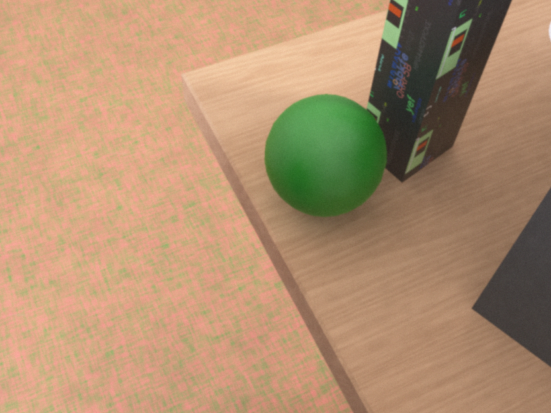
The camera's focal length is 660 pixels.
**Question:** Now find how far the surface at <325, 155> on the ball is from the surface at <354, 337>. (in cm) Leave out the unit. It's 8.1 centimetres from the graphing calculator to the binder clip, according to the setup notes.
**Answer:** 9.8

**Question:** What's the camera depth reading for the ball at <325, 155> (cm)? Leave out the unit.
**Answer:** 34

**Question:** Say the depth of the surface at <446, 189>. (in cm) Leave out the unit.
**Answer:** 40.7

